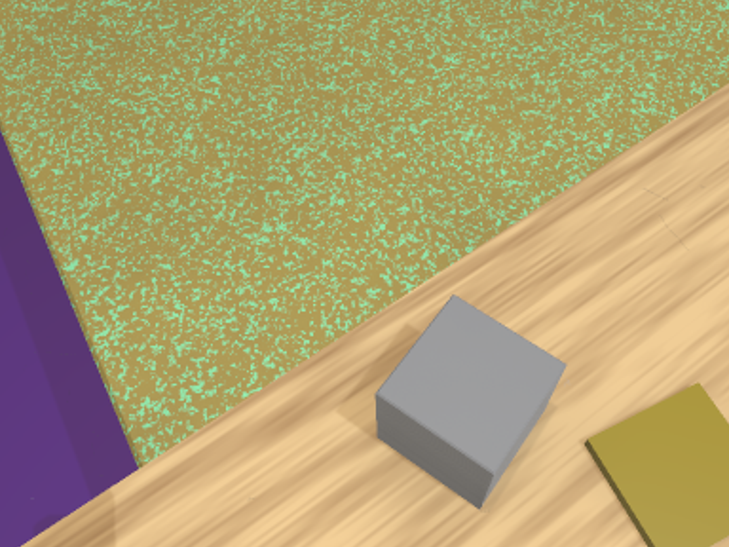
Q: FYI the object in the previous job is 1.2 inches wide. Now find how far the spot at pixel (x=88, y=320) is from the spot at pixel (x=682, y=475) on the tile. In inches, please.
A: Around 9 inches.
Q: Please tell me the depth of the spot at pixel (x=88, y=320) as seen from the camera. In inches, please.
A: Around 12.2 inches.
